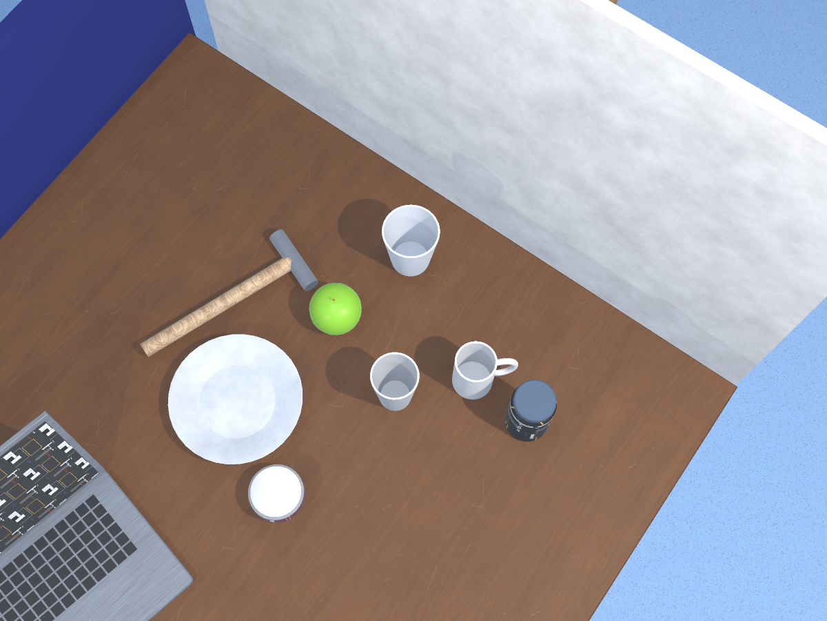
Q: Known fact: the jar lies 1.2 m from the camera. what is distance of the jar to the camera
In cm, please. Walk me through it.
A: Distance = 120.0 cm (given)
There's nothing to calculate: the depth is 120.0 cm.
